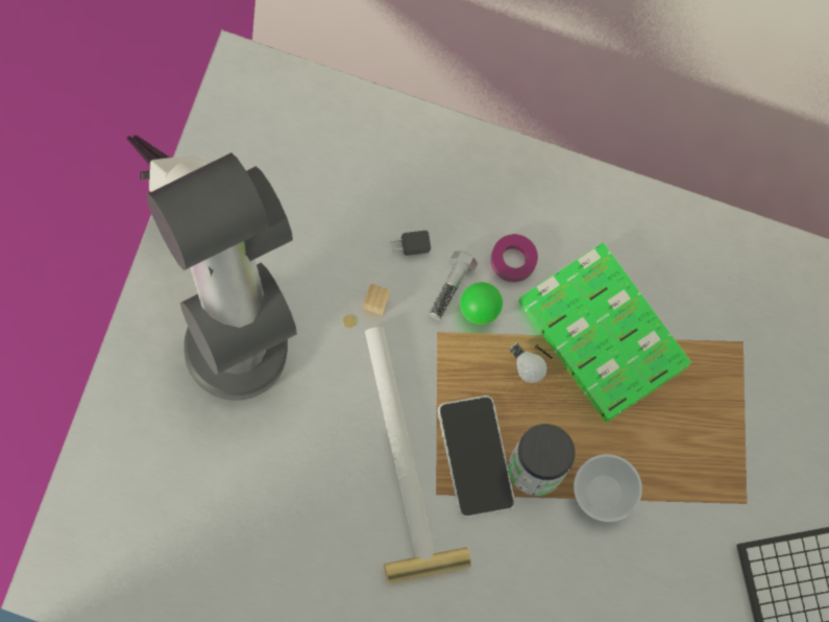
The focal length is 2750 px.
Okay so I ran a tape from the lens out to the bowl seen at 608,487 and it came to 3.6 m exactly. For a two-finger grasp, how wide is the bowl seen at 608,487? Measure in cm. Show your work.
Depth ≈ 360.0 cm (from the question)
Opposite edges: (583, 464), (631, 512)
Span in the image = √((631 - 583)² + (512 - 464)²) = 68 px
Actual span = depth · span in the image / focal length = 360.0 · 68 / 2750 = 8.9 cm
